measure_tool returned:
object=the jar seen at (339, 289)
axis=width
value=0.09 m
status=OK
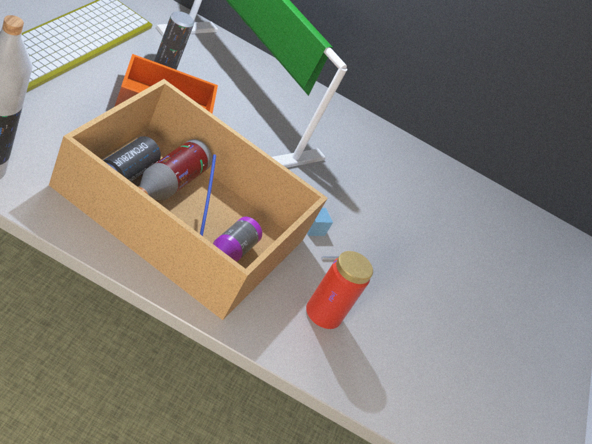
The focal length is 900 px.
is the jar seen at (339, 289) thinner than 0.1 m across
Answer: yes
